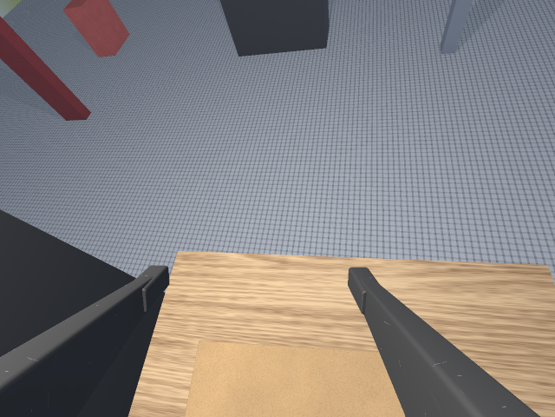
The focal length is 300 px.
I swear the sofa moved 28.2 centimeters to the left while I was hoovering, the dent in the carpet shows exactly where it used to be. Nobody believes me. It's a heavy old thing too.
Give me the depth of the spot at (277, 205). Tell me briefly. Close to 153.9 centimeters.
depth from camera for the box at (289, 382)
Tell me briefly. Looks like 31.7 centimeters.
